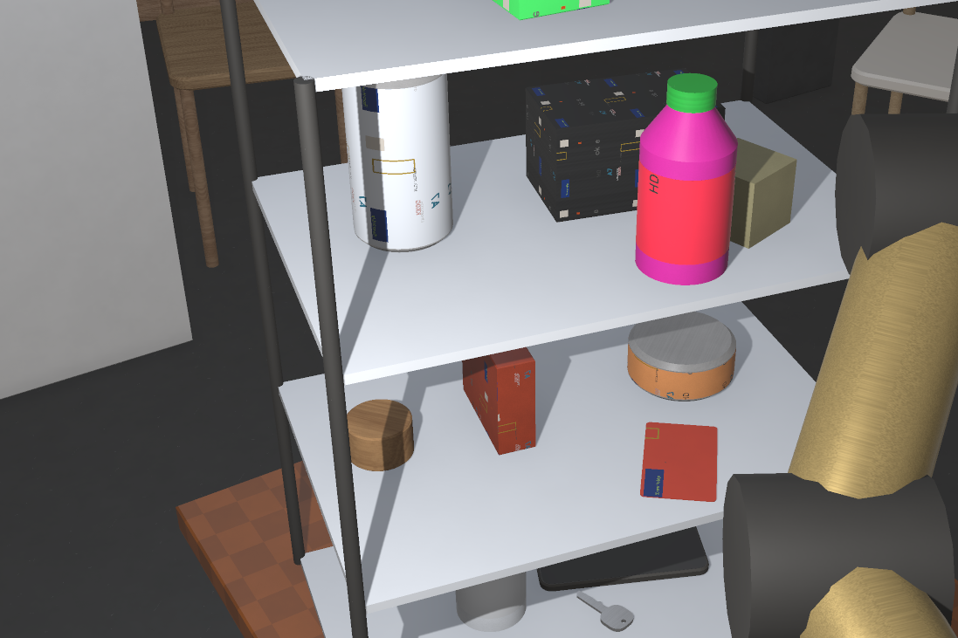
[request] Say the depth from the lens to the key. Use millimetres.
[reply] 1113
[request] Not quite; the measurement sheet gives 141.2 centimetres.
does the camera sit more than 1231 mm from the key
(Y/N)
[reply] Y.
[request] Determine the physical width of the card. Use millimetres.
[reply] 68
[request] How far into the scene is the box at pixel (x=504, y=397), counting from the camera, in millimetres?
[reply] 1239
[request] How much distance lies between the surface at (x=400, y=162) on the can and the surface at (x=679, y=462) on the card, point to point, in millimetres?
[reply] 395
